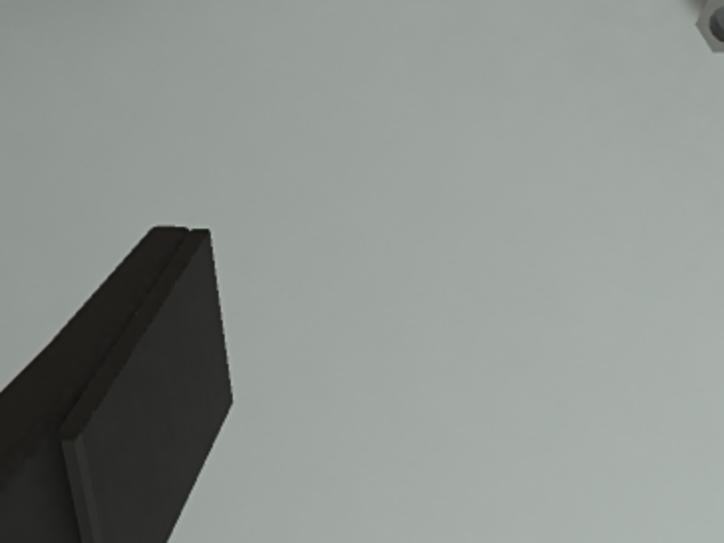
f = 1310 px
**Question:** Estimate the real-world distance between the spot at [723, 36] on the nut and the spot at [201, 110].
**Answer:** I get 5.9 inches.

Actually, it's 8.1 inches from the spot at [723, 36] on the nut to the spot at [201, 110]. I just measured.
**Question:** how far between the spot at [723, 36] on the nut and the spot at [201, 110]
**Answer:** That's given as 8.1 inches.

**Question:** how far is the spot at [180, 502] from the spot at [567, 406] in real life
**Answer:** I get 12.6 inches.

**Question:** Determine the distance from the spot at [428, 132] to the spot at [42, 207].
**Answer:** Straight line: 7.4 inches.

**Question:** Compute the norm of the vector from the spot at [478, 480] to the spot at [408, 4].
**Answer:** It comes to 7.7 inches.

